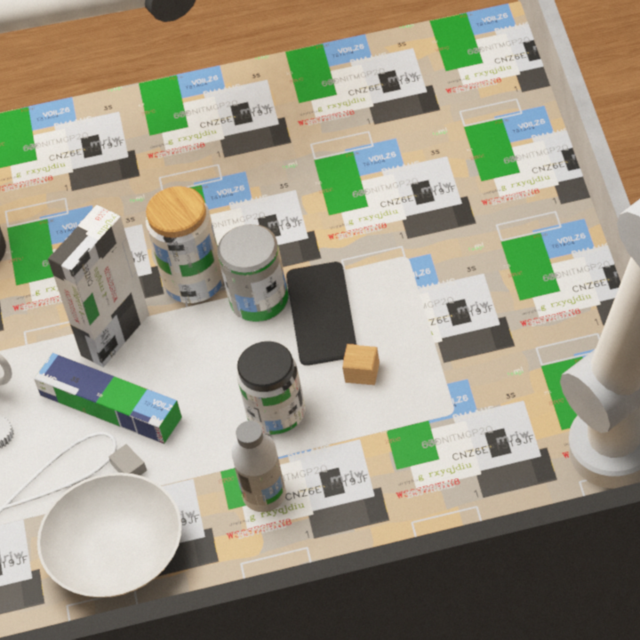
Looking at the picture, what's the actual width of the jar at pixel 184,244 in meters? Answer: In reality, the jar at pixel 184,244 is 0.08 m wide.
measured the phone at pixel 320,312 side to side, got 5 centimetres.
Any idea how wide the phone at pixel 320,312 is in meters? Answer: The width across the phone at pixel 320,312 works out to 0.05 m.
